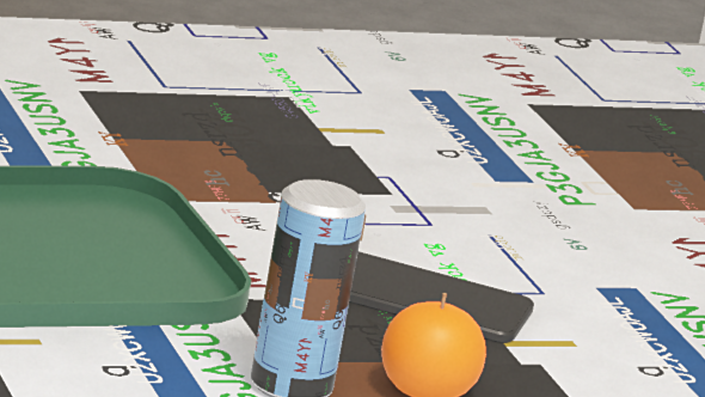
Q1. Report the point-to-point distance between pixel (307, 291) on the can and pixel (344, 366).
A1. I get 0.1 metres.

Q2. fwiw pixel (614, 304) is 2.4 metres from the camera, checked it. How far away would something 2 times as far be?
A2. That would be 4.8 metres.

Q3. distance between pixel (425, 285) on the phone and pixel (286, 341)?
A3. Straight line: 0.2 metres.

